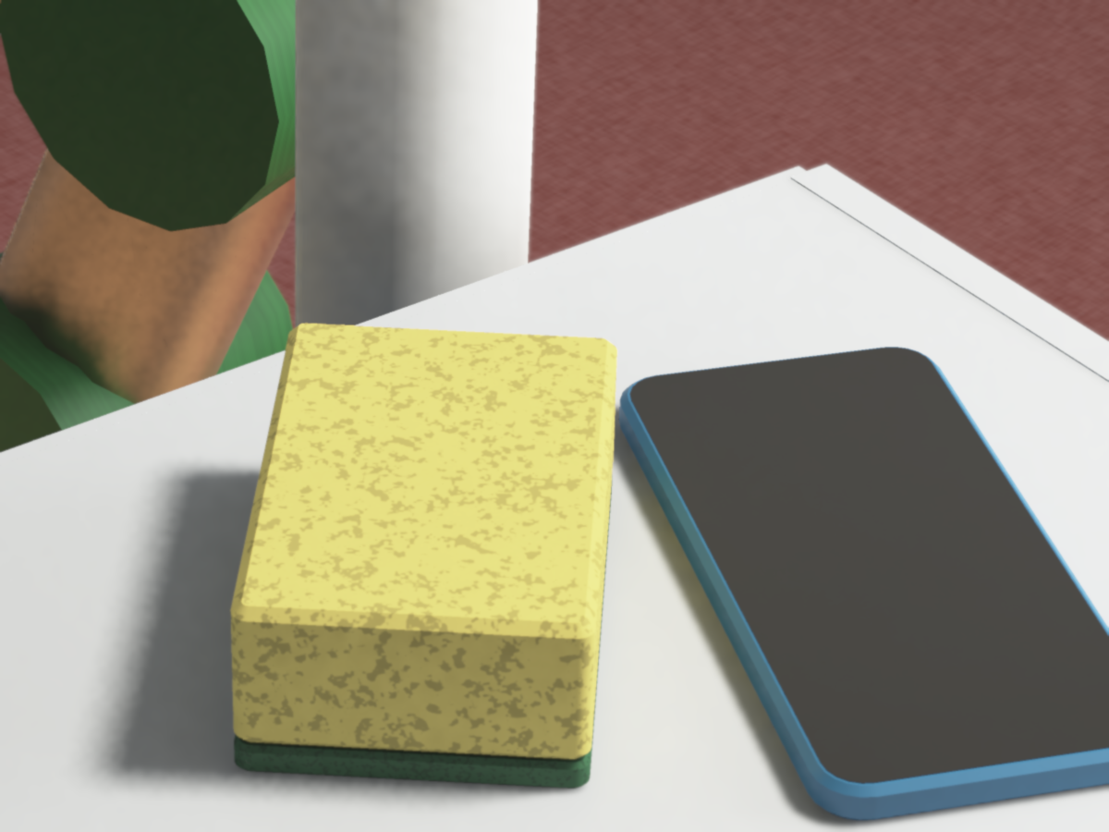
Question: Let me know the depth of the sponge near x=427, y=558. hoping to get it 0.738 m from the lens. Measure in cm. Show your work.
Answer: Real size ≈ 6.6 cm
Endpoints: (244, 544), (605, 564)
Size in the image = √((605 − 244)² + (564 − 544)²) = 362 px
Focal length ≈ 3980 px
Distance from the camera = focal length × real size / size in the image = 3980 × 6.6 / 362 = 72.6 cm
